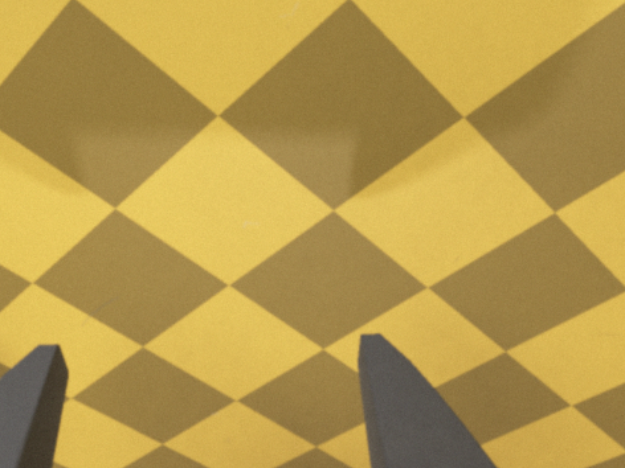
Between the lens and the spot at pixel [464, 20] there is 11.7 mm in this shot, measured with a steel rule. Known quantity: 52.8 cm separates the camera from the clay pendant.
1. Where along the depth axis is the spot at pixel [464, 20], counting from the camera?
About 11.7 cm, going by the photo. Is 11.7 mm a typo?
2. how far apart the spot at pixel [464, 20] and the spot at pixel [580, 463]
The distance is about 14.9 cm.
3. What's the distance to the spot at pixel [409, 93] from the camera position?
I'd estimate 12.6 cm.
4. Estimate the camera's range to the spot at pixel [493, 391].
Maybe 18.6 cm.
